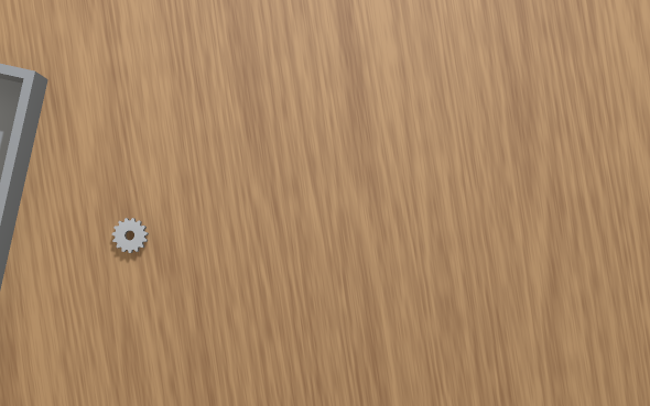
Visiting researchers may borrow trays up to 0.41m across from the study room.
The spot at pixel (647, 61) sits 3.2m from the camera.
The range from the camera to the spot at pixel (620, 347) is 3.19m.
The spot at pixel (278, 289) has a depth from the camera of 3.2m.
